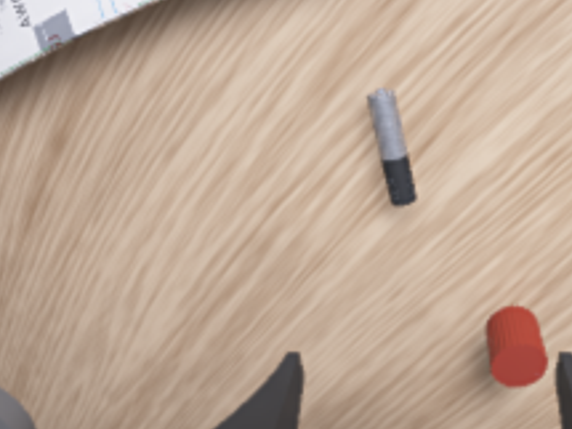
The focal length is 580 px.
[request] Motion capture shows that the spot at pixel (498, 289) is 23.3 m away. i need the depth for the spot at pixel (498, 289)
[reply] Roughly 23.3cm. The 23.3 m figure must have the wrong number or unit.
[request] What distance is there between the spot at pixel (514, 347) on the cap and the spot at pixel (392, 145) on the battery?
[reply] 9.5cm
